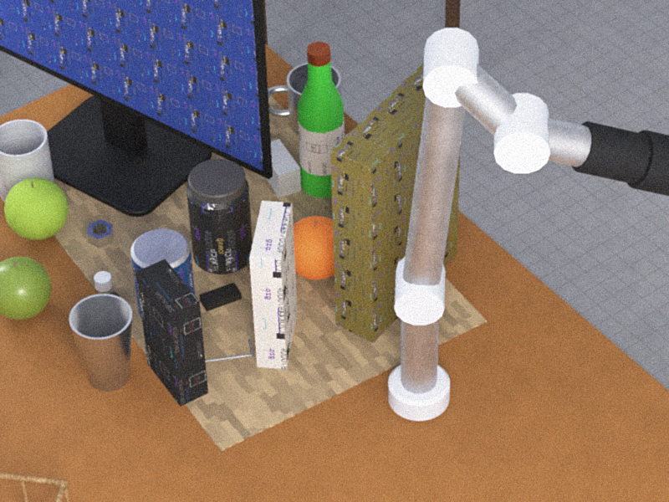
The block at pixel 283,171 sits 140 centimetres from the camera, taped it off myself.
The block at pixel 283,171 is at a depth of 140 centimetres.
